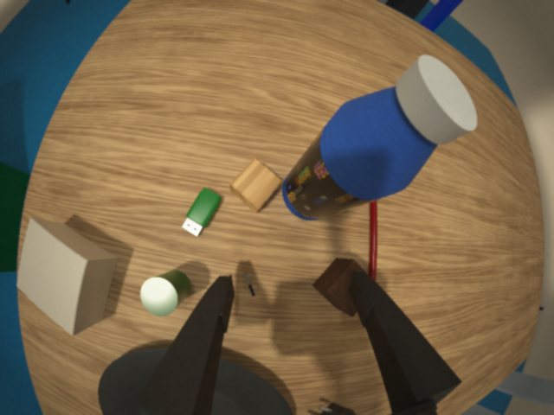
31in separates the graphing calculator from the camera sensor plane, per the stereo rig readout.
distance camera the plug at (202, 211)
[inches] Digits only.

6.7

